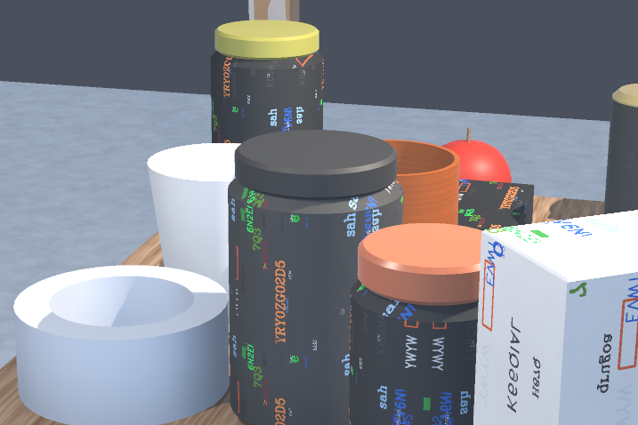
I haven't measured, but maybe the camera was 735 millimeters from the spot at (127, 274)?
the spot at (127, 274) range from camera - 844 millimeters.
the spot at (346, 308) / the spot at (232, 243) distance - 66 millimeters.
